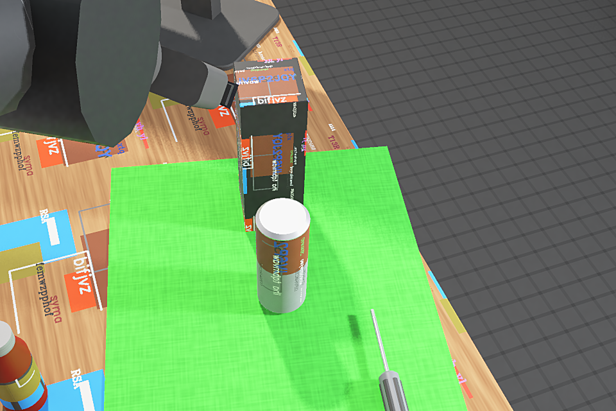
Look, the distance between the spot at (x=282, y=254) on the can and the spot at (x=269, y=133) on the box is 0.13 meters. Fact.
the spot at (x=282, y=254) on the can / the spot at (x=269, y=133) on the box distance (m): 0.13
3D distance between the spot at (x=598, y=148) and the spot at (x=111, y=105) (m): 2.174
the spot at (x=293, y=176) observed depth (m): 0.838
